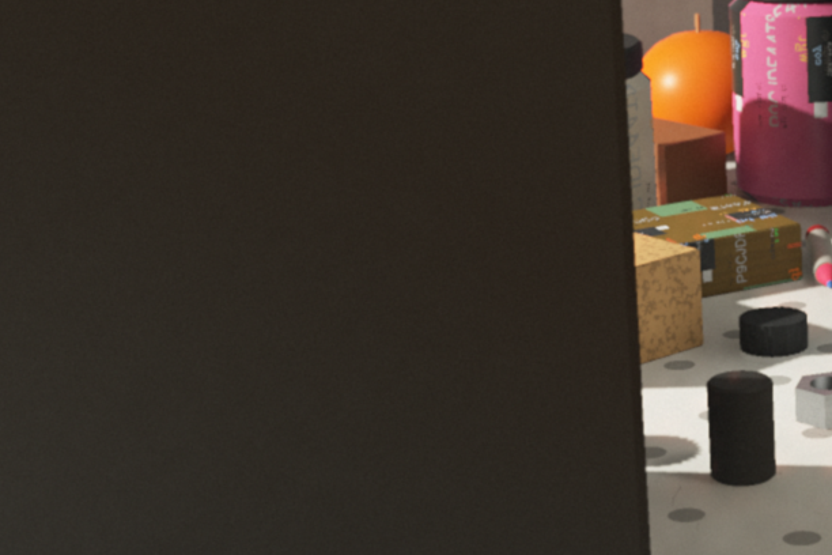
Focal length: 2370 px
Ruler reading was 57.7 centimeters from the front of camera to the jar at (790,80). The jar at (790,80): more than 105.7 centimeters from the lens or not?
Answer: no
